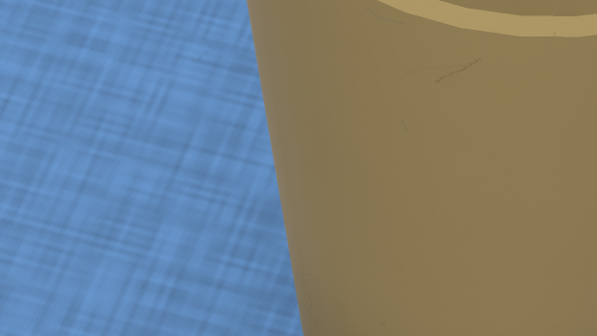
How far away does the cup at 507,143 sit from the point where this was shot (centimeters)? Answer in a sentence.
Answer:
The distance from the camera to the cup at 507,143 is 37.6 centimeters.
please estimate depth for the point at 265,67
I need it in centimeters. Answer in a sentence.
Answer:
The distance between the lens and the point at 265,67 is 40.1 centimeters.
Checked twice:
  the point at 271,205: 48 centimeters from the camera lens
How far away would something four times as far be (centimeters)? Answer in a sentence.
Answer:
It works out to 192 centimeters.
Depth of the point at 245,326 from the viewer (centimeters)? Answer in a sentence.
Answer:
The camera is separated from the point at 245,326 by 46.6 centimeters.
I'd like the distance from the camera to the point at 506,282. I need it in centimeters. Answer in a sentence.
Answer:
Seen from the camera, the point at 506,282 lies at a depth of 40.8 centimeters.
